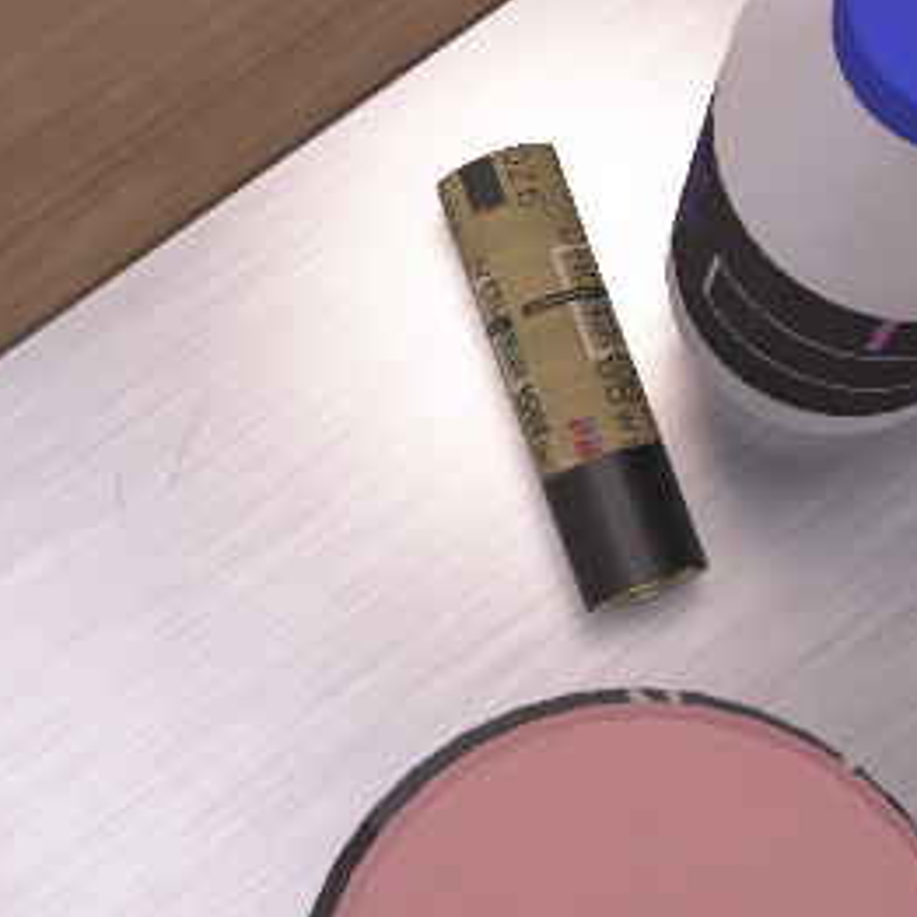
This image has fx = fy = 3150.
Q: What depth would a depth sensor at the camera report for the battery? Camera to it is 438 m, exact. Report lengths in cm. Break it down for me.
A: 438 m can't be right, so I'll go by the picture.
True span: about 6.6 cm
Opposite edges: (490, 156), (652, 600)
Span in pixels = sqrt((652 - 490)^2 + (600 - 156)^2) = 473 px
Depth = focal length * true span / span in pixels = 3150 * 6.6 / 473 = 44.0 cm
